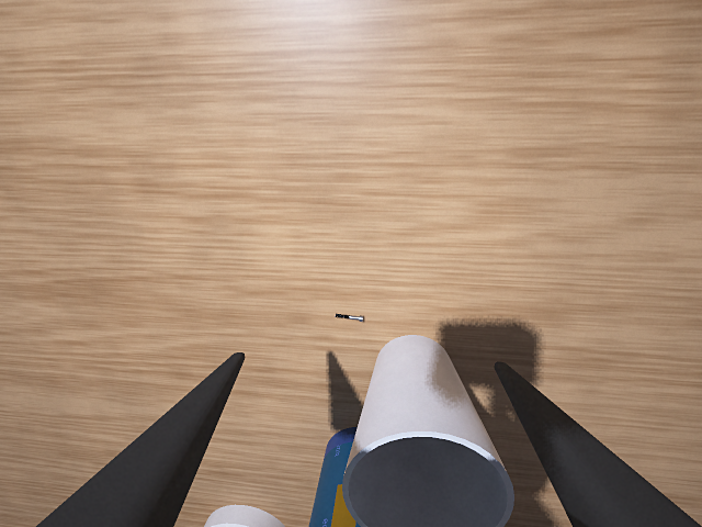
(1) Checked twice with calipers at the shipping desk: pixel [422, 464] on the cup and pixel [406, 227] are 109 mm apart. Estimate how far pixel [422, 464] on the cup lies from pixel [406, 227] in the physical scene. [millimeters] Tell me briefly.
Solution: It's 109 mm.
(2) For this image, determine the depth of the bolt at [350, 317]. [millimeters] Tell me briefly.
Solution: The depth is 174 mm.
